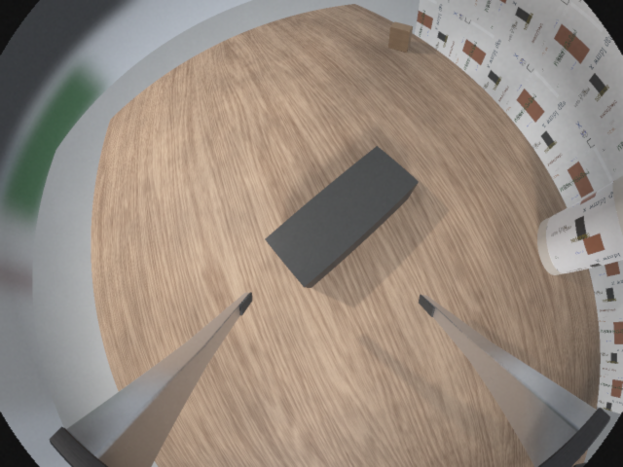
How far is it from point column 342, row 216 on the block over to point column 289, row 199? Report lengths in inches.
2.5 inches
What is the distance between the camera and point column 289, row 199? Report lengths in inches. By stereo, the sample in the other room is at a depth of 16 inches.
7.8 inches
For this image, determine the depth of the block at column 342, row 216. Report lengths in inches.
6 inches
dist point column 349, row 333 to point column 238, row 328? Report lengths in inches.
3.7 inches
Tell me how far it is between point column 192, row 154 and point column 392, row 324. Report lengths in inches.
11 inches
